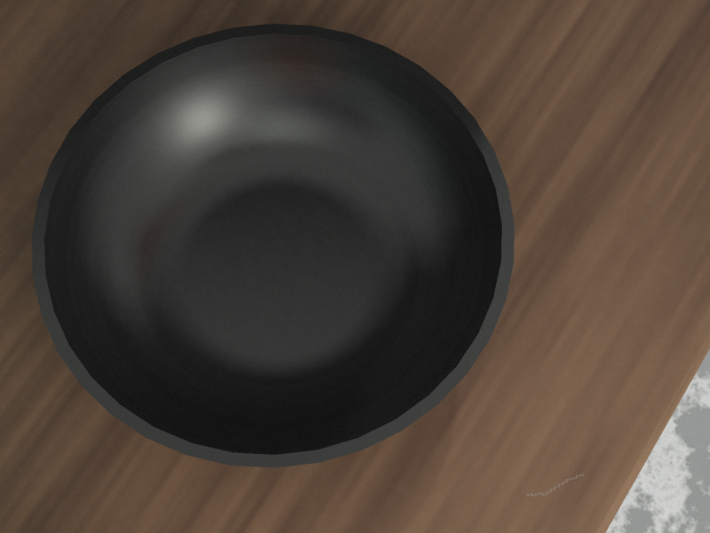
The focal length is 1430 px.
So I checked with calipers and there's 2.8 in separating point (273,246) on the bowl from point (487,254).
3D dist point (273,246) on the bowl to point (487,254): 2.8 in
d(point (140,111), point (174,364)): 3.2 in
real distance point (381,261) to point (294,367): 1.7 in
